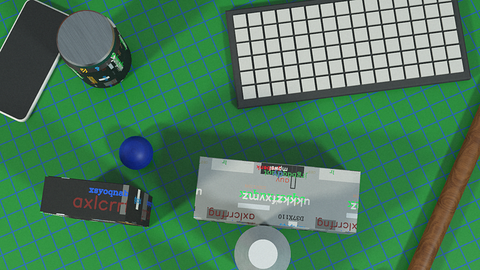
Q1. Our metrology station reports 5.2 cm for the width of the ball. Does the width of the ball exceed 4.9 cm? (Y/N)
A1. Y

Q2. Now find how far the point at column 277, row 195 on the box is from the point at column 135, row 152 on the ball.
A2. 23.1 cm

